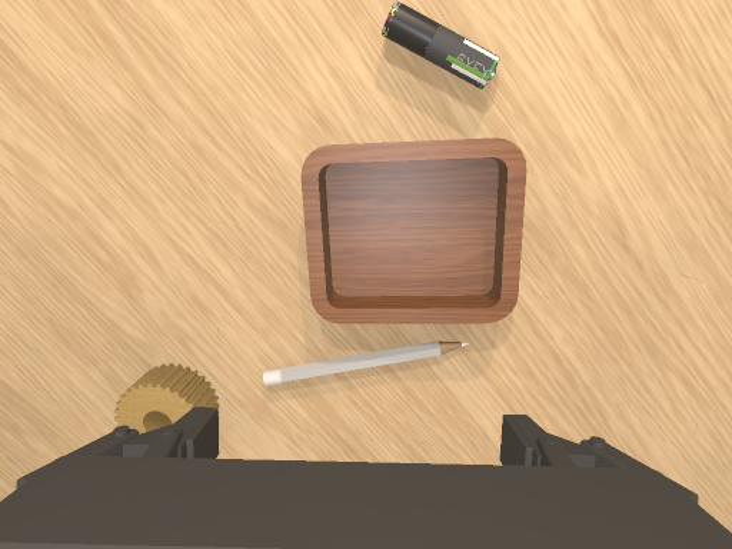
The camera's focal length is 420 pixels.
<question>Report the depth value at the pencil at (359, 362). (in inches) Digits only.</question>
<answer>8.9</answer>
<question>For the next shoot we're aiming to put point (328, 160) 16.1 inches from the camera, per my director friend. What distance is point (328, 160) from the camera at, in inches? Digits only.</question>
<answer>7.3</answer>
